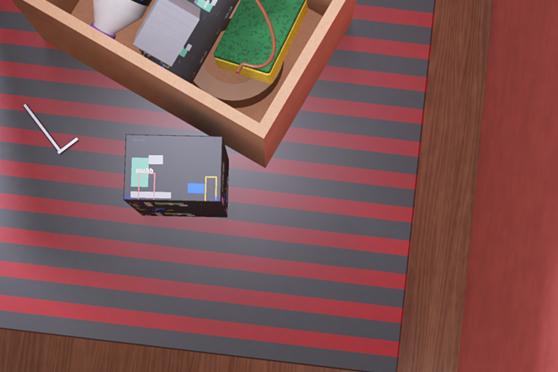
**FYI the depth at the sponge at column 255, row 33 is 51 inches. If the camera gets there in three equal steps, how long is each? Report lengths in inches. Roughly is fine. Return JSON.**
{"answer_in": 17}

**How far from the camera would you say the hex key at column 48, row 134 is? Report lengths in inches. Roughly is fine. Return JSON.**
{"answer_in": 54}

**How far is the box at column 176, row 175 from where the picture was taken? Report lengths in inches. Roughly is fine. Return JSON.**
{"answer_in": 47}

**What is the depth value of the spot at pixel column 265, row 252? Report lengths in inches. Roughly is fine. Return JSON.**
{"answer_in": 54}

